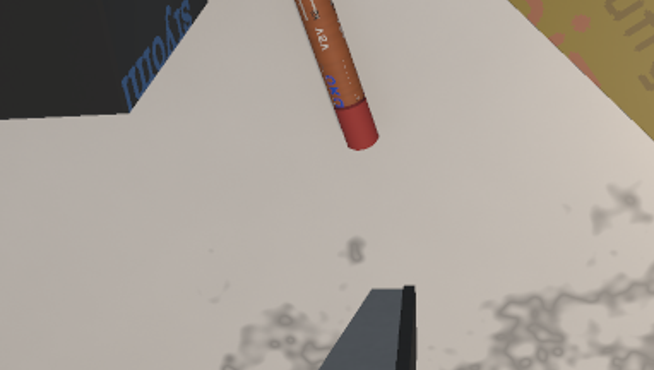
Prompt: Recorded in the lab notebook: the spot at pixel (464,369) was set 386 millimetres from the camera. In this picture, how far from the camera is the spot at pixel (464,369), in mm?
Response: 386 millimetres

